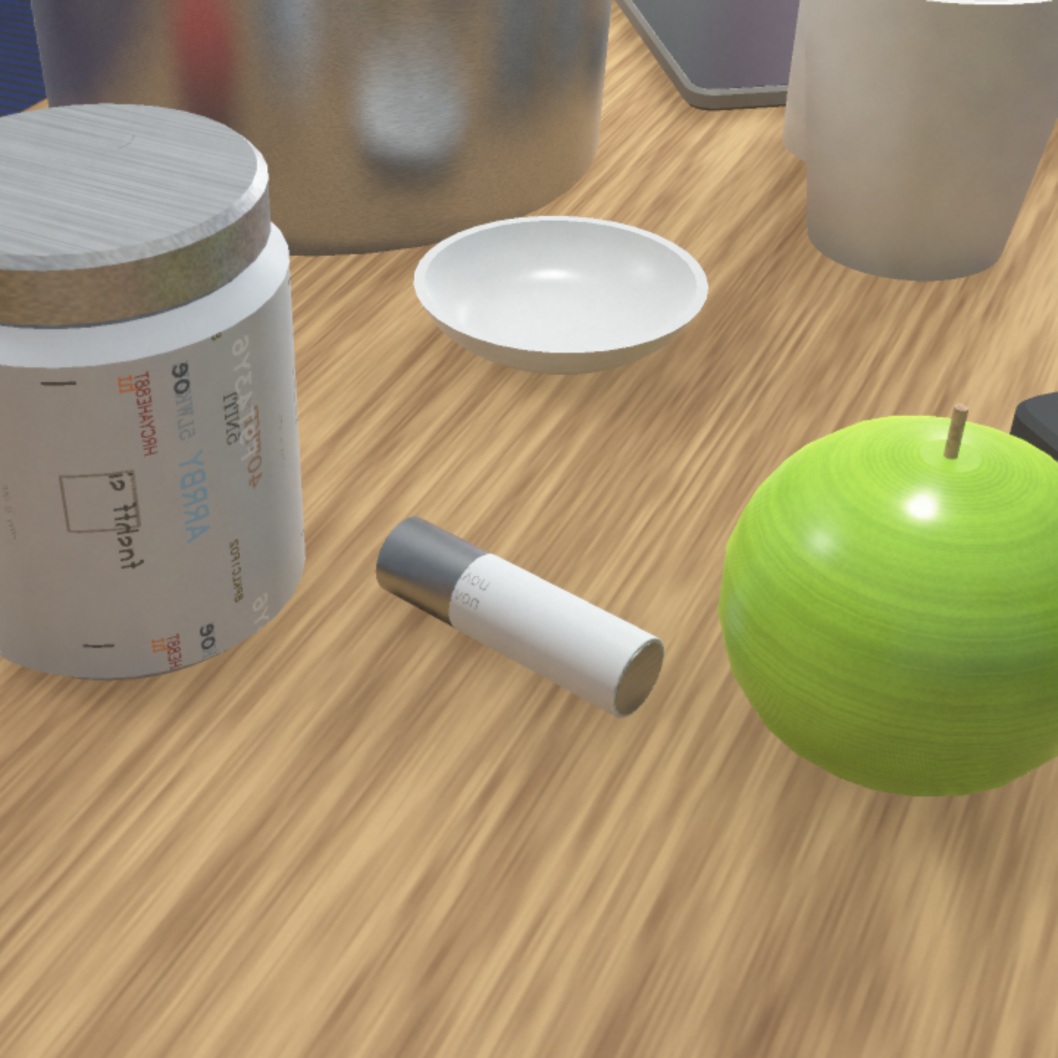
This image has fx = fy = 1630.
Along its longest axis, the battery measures 0.067 m.
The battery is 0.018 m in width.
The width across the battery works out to 0.018 m.
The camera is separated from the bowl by 0.487 m.
